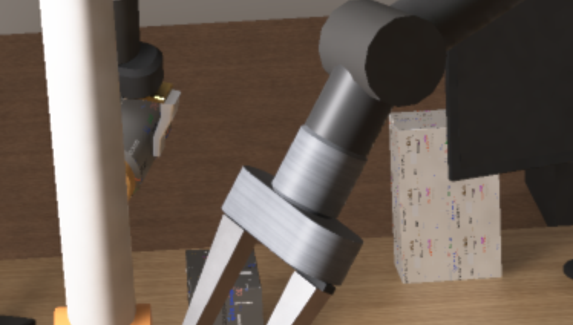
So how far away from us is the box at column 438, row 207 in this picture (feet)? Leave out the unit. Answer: 10.8
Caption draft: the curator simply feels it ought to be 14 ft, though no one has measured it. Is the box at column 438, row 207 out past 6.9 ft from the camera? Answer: Yes.
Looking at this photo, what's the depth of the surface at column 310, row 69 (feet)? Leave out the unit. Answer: 23
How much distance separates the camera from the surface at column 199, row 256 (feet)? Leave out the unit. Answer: 10.4
